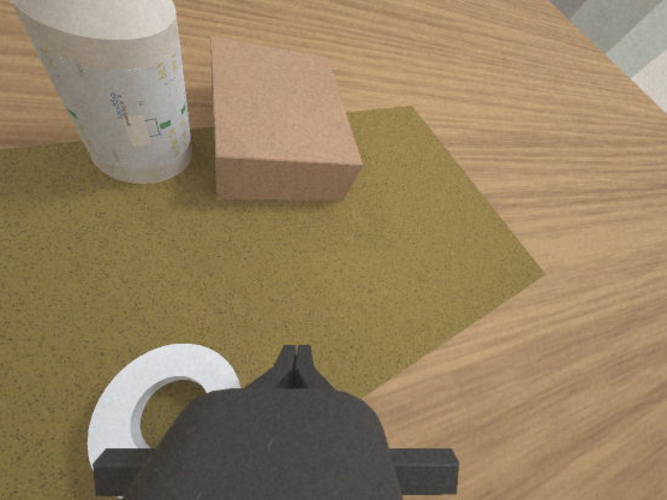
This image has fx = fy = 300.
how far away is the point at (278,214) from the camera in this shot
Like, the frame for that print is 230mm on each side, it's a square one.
225mm.
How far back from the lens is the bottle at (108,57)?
130mm.
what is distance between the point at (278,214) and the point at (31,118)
180mm.
